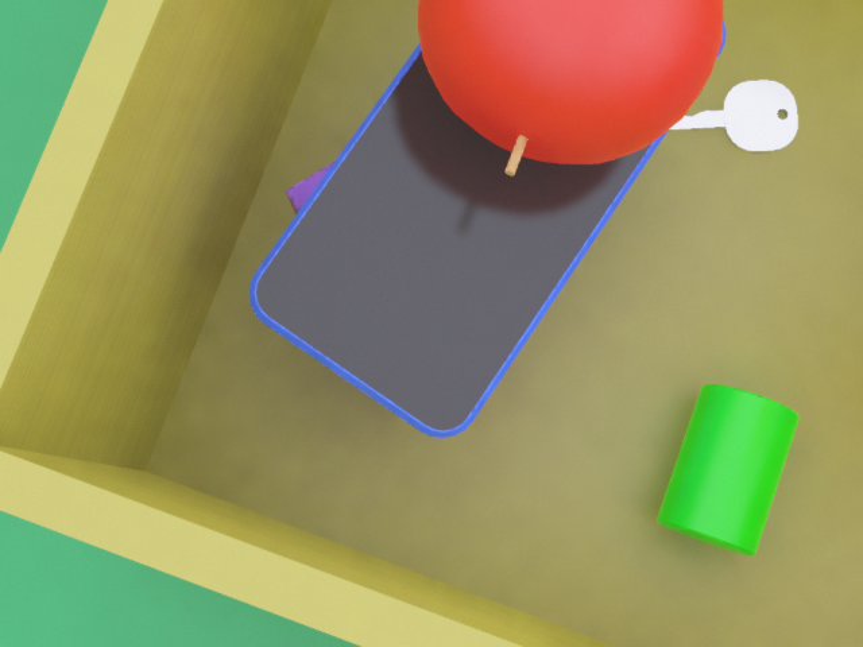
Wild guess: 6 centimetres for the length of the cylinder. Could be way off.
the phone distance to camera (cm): 37
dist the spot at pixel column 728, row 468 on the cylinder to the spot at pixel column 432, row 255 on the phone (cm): 12
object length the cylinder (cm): 5
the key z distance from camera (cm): 45
